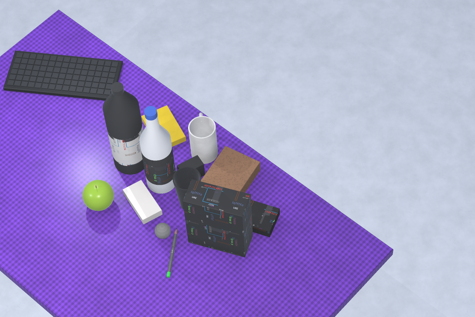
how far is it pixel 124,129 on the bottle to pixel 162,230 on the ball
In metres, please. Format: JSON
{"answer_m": 0.26}
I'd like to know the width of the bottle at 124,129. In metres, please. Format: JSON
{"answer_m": 0.09}
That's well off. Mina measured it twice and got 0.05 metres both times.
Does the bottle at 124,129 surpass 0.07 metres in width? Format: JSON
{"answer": false}
